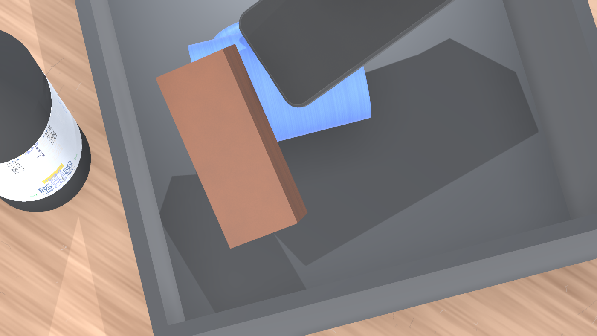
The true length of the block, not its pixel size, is 12 centimeters.
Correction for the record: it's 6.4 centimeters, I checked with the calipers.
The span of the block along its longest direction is 6.4 centimeters.
